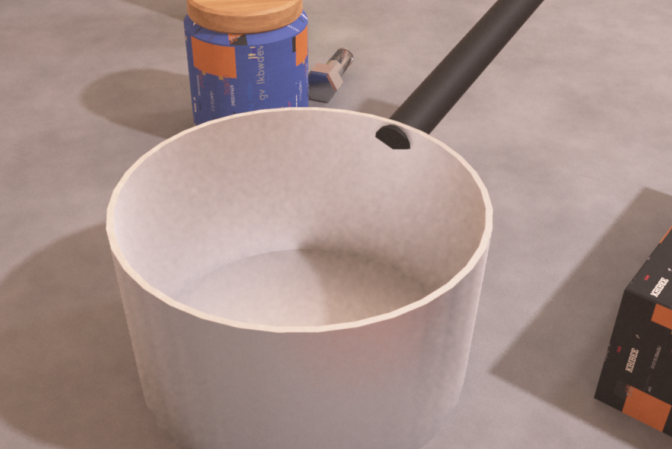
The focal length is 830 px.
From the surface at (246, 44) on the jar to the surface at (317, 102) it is 13 centimeters.
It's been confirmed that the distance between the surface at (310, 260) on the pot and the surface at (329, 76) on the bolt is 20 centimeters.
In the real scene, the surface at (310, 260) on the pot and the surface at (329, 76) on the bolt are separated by 20 centimeters, point to point.
